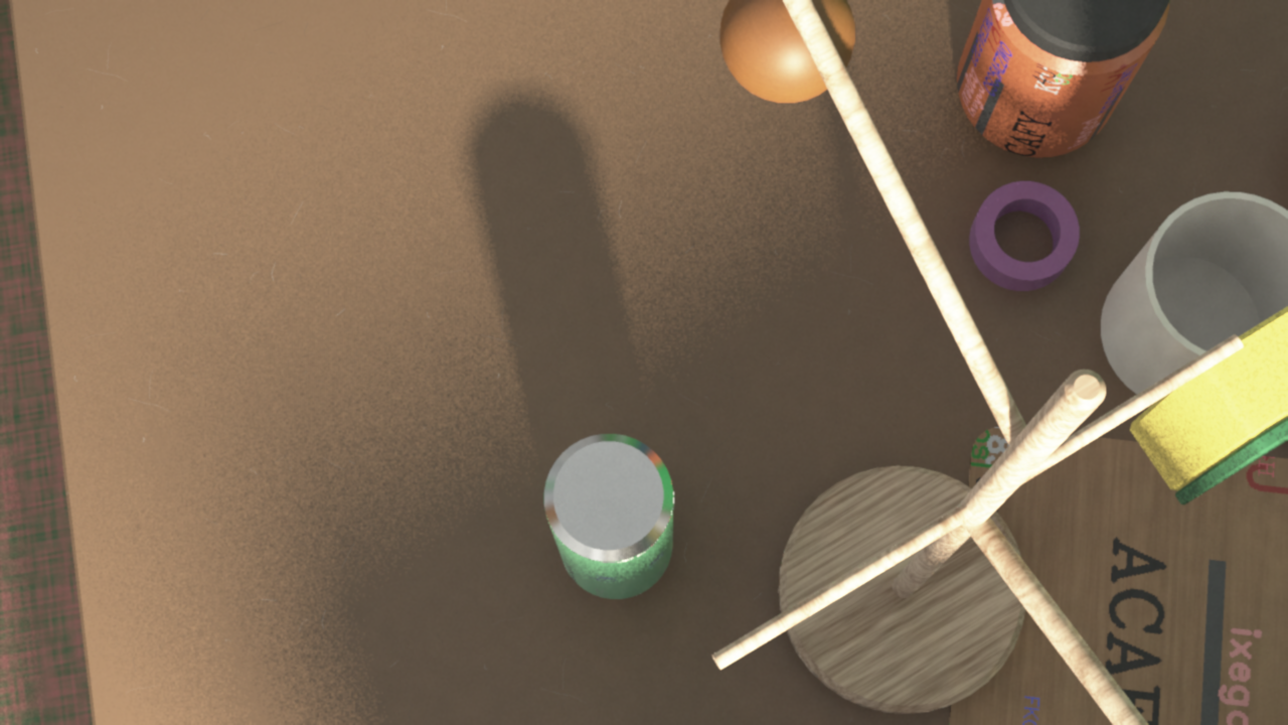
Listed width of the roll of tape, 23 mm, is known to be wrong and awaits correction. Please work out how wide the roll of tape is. I'd put it at 49 mm.
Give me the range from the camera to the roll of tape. It's 955 mm away.
